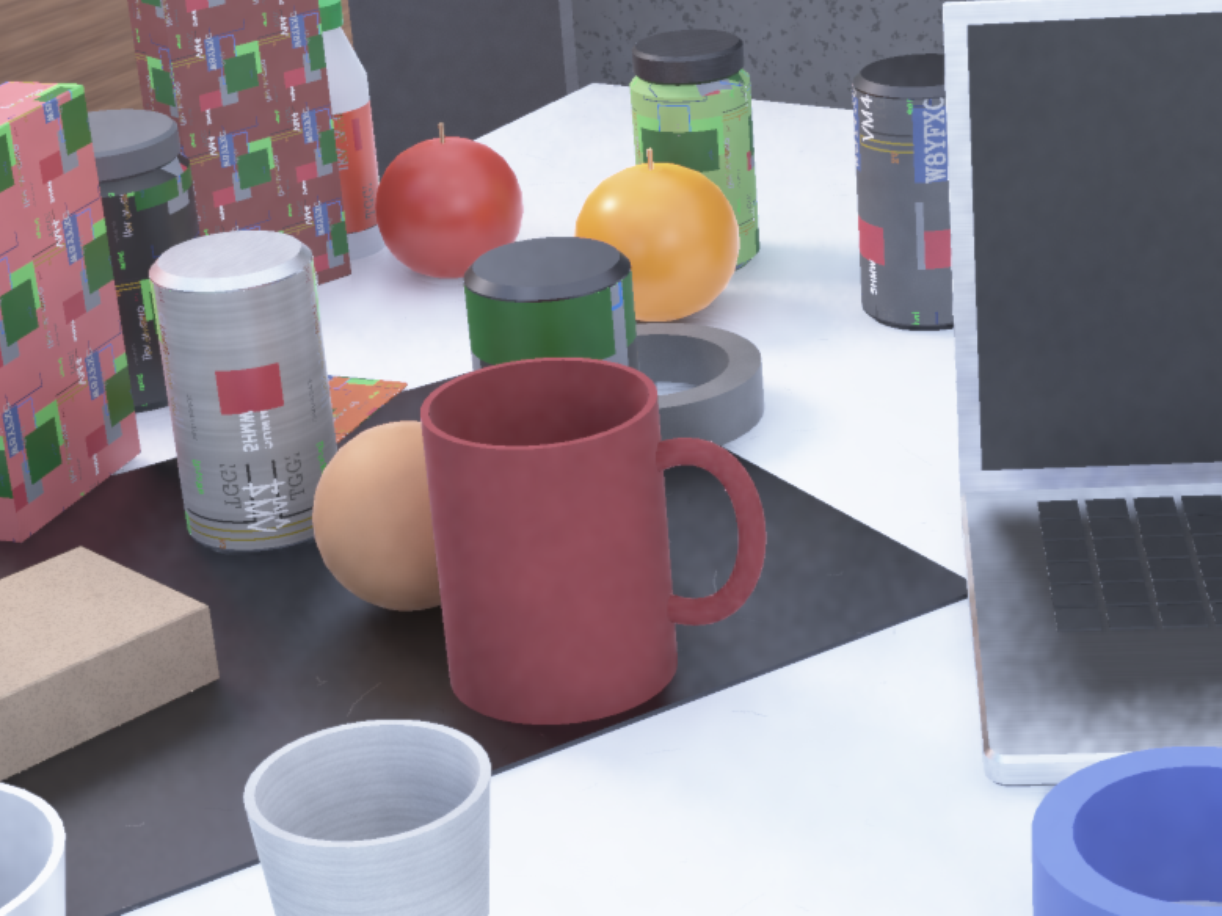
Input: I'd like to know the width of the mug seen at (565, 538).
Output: 11.7 centimetres
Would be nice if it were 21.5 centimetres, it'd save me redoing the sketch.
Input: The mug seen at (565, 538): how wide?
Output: 11.7 centimetres
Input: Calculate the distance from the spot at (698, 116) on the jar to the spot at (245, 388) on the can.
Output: 35.9 centimetres
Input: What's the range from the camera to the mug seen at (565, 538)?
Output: 92.3 centimetres
